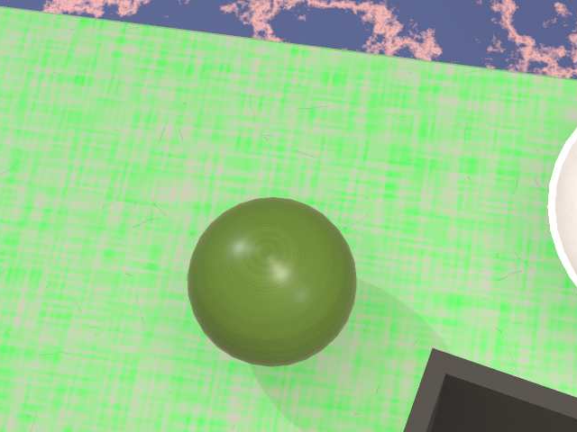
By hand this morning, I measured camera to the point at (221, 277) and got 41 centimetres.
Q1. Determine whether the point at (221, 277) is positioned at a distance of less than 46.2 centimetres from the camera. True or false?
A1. True.

